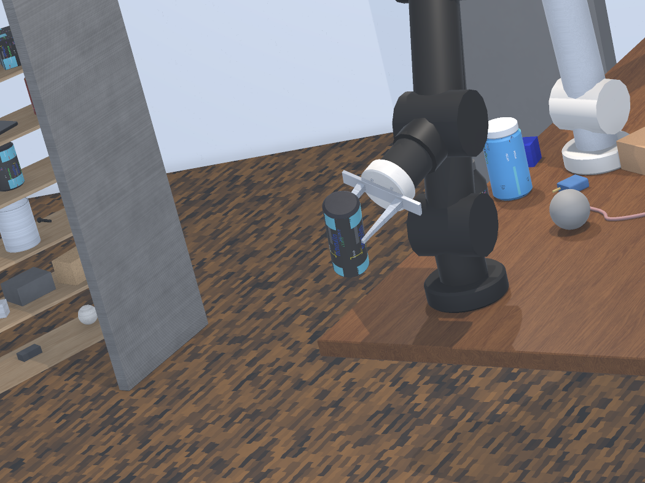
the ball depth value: 337 centimetres
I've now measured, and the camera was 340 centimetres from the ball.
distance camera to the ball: 340 centimetres
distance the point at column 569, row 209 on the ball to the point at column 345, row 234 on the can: 59 centimetres
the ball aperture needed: 7 centimetres
